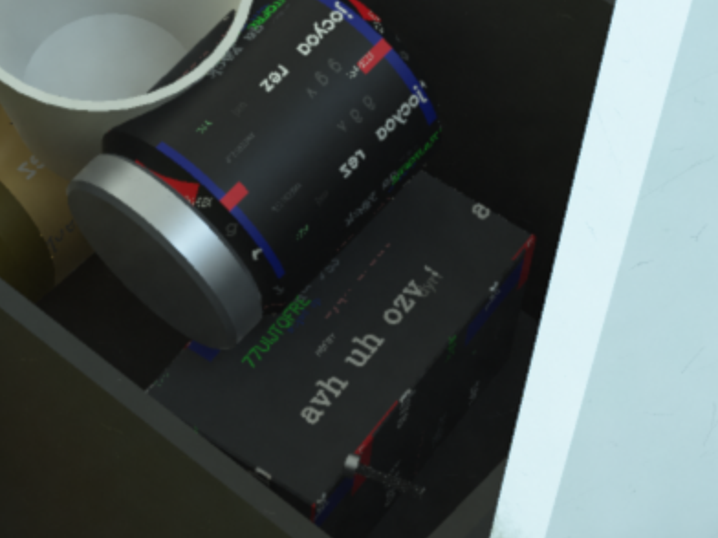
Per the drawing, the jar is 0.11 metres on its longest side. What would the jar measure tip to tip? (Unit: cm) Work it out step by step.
True size = 11.0 cm (given)
So the length is 11.0 cm.
